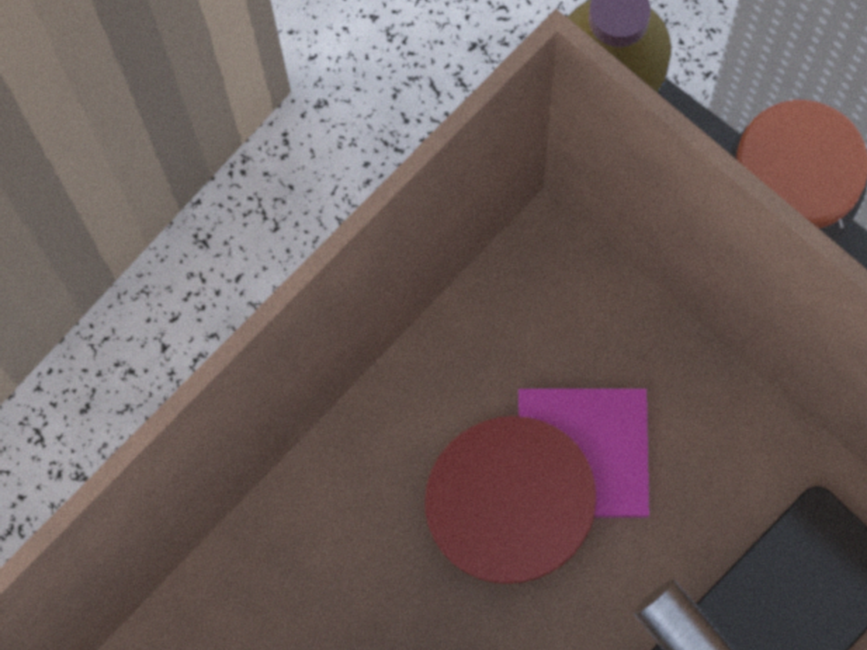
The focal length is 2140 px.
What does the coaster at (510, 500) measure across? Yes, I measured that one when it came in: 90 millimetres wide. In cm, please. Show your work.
True span = 9.0 cm (given)
Answer: 9.0 cm
